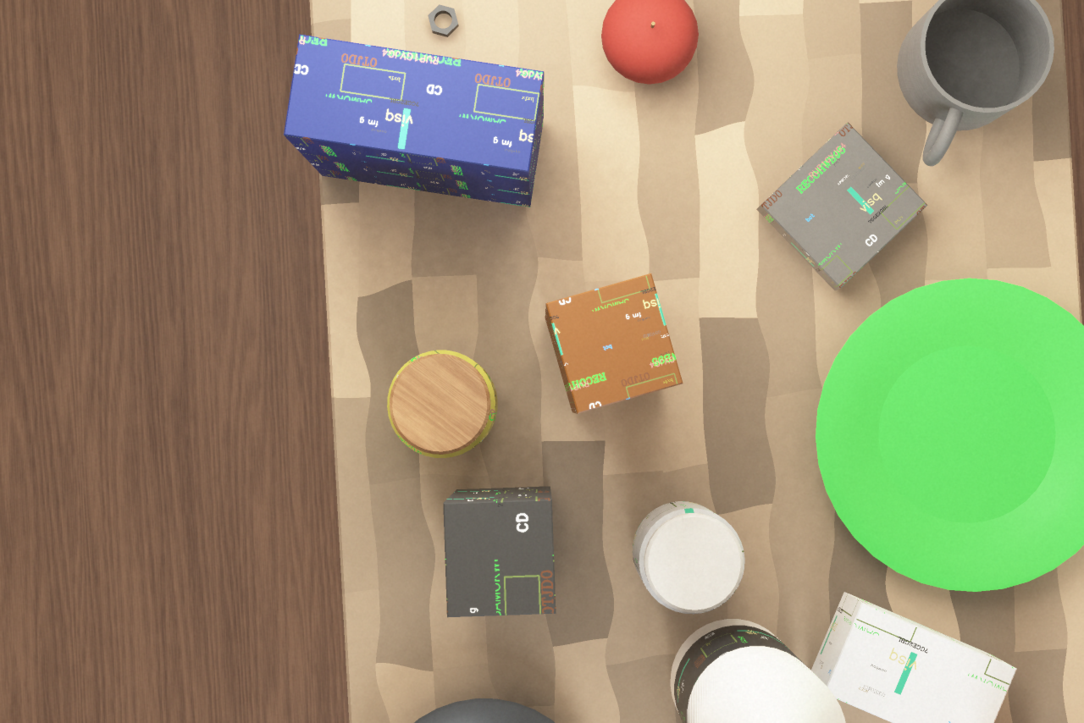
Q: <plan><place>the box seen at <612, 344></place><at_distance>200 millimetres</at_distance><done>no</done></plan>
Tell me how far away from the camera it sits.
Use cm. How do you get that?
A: Actual size ≈ 6.8 cm
Endpoints: (557, 359), (667, 328)
Size in pixels = sqrt((667 - 557)^2 + (359 - 328)^2) = 114 px
Focal length ≈ 1940 px
Depth = focal length * actual size / size in pixels = 1940 * 6.8 / 114 = 115.7 cm
